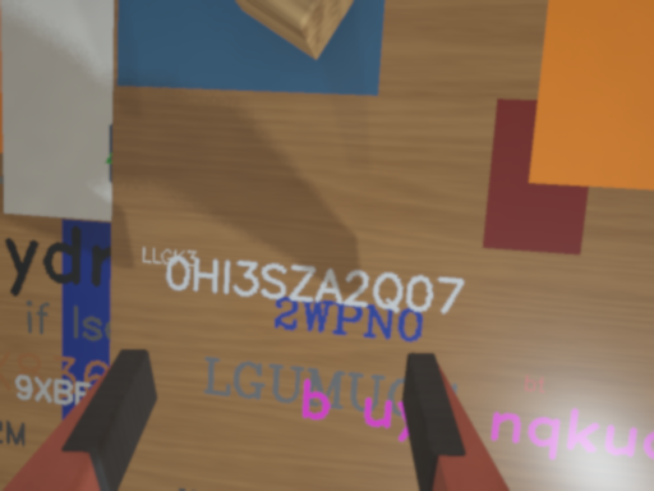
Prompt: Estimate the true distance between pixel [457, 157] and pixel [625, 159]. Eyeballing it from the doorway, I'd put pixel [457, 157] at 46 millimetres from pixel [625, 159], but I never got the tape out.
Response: My estimate is 47 millimetres.

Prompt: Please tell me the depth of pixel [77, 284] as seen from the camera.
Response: Pixel [77, 284] sits about 161 millimetres away.

